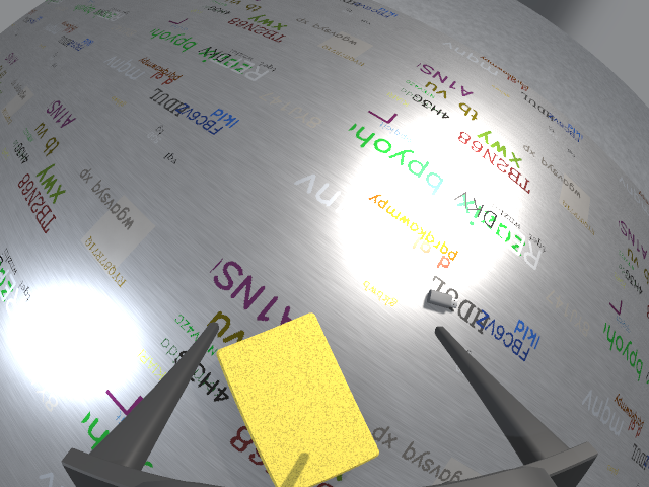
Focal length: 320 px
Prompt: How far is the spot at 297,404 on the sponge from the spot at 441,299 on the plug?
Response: Roughly 5.6 inches.

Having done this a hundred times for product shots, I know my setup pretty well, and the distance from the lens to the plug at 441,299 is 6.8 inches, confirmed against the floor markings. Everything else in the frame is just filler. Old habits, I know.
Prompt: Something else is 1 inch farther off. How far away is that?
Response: 7.8 inches.

